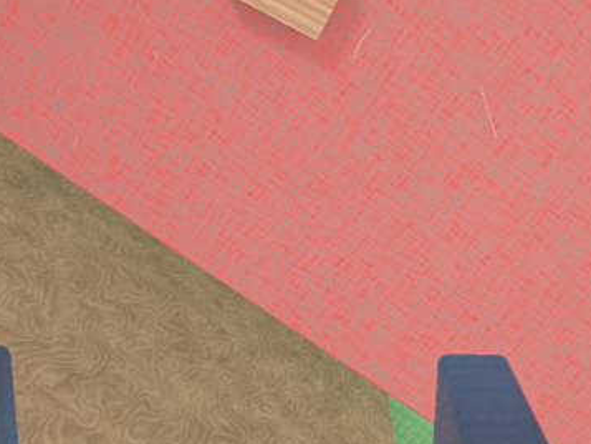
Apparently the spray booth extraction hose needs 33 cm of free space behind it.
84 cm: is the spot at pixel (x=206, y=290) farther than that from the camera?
yes
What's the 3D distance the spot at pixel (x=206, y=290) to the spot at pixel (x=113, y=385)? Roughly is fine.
37 cm
